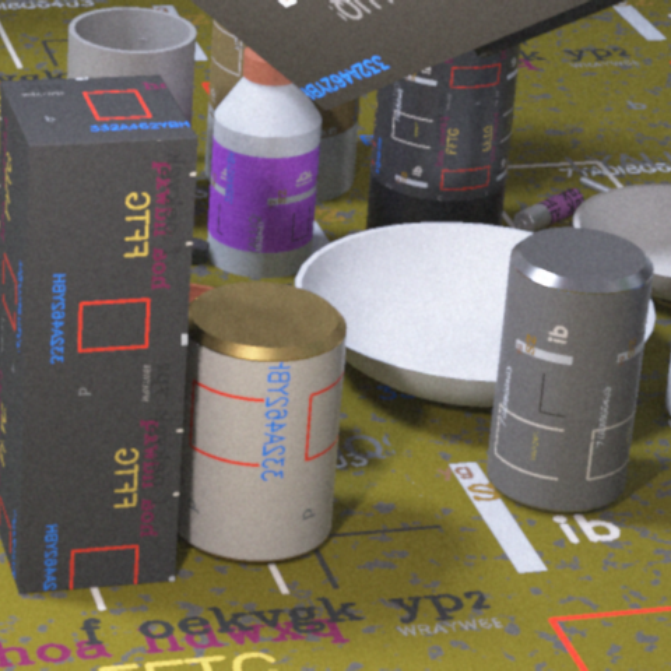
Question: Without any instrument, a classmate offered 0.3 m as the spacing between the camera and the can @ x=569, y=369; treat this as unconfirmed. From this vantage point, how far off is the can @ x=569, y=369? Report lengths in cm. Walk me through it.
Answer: Real size ~ 6.5 cm
Opposite edges: (498, 361), (638, 380)
Apparent size = sqrt((638 - 498)**2 + (380 - 361)**2) = 141 px
Focal length ~ 2860 px
Depth = focal length * real size / apparent size = 2860 * 6.5 / 141 = 131.8 cm
